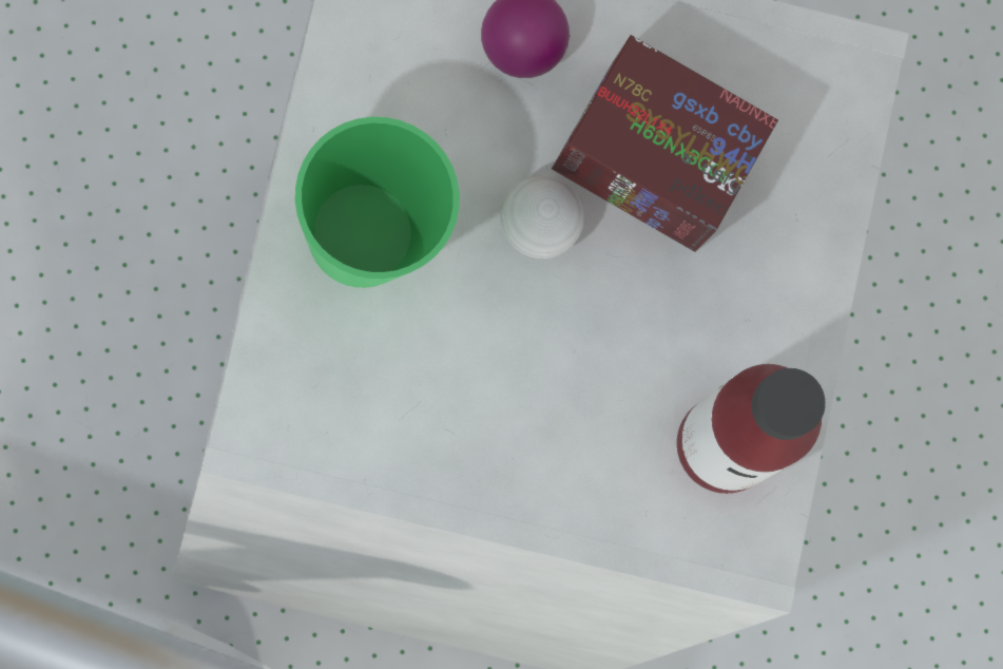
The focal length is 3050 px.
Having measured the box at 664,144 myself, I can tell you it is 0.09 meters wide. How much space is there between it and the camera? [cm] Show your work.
True size = 9.0 cm (as stated)
Edge pixels: (590, 101), (739, 187)
Apparent size = √((739 − 590)² + (187 − 101)²) = 172 px
Distance = focal length × true size ÷ apparent size = 3050 × 9.0 ÷ 172 = 159.6 cm
